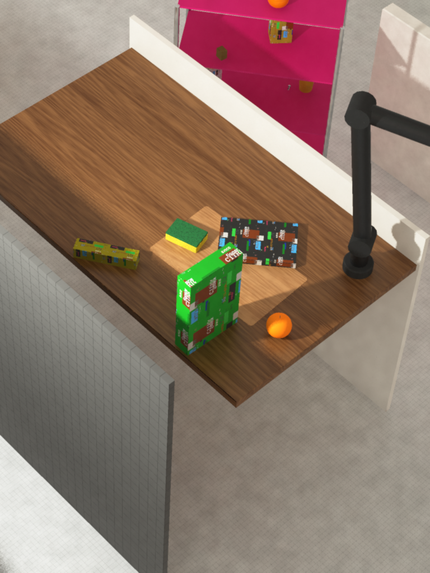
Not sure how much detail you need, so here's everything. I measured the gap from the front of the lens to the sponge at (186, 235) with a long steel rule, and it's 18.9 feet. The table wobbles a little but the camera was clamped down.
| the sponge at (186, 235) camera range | 18.9 feet. |
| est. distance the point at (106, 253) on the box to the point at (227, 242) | 1.6 feet. |
